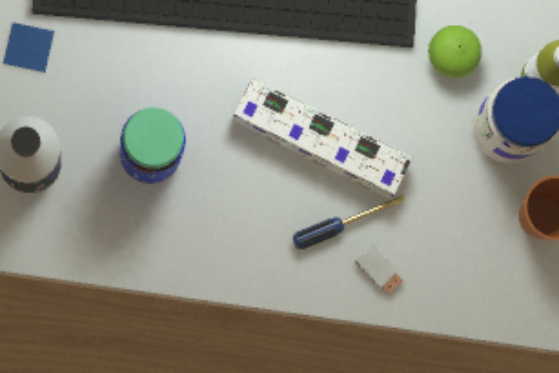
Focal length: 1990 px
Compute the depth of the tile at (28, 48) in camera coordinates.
about 2.23 meters
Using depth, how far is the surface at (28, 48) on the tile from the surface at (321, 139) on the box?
about 0.35 meters
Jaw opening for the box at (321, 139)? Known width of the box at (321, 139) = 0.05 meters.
0.05 meters
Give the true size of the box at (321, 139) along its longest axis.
about 0.19 meters
